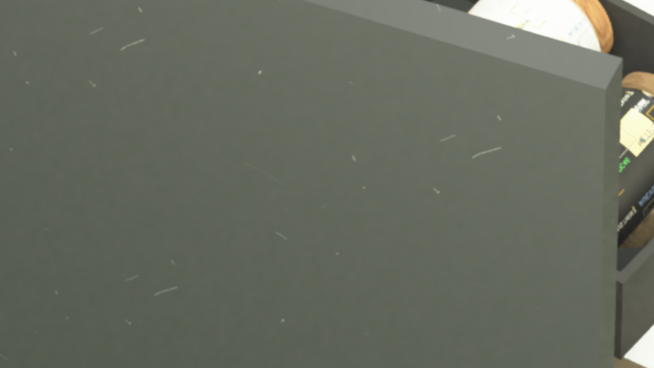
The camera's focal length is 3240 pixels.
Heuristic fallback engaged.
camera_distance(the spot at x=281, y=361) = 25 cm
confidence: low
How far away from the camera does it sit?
164 cm.
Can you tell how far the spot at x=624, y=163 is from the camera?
203 cm.
